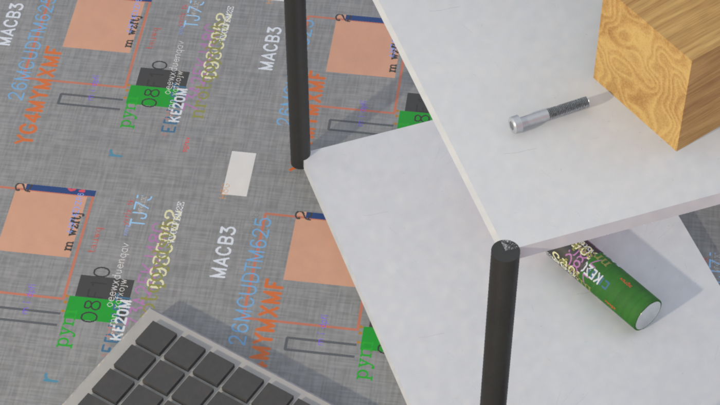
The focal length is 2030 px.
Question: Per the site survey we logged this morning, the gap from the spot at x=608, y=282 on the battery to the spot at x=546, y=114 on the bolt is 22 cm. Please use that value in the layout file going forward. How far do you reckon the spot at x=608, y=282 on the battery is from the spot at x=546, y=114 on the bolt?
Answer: It's 22 cm.

